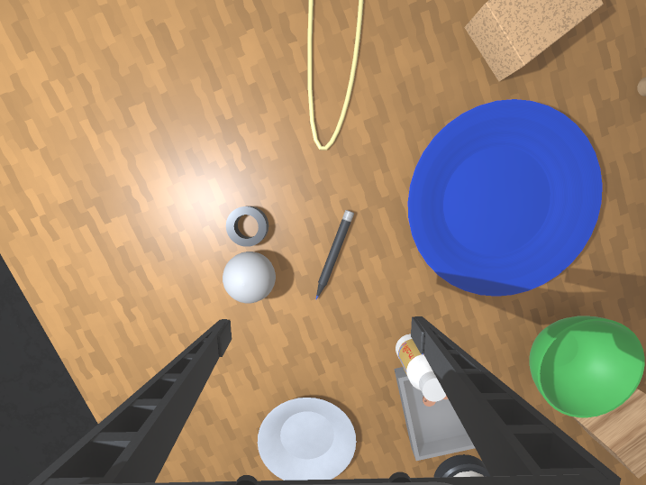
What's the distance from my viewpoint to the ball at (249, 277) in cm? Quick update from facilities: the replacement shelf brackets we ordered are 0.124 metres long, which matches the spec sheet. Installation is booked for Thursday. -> Somewhere near 36.5 centimetres.
